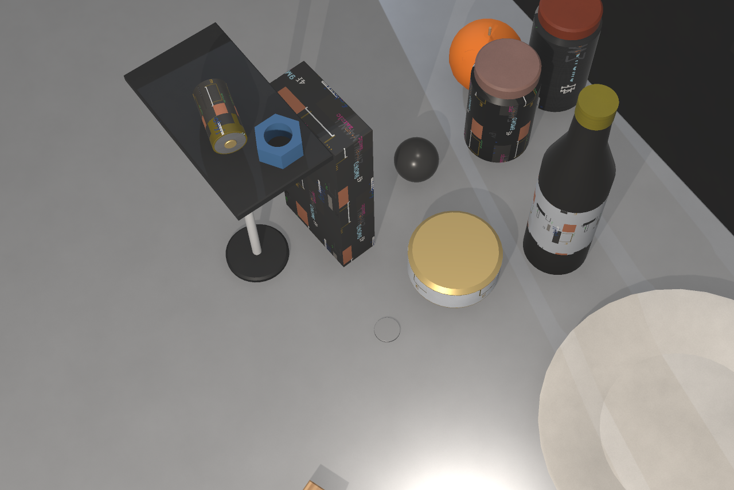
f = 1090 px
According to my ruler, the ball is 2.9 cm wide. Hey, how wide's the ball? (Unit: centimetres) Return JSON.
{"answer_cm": 2.9}
